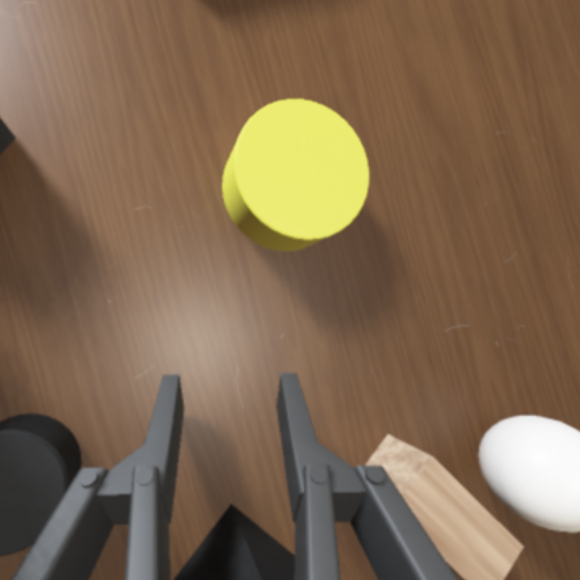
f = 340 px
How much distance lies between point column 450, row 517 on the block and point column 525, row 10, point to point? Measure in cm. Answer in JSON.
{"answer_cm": 25.8}
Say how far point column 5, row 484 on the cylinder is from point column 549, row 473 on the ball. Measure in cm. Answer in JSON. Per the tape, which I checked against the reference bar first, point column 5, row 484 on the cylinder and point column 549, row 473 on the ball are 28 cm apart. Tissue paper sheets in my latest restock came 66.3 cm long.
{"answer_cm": 28}
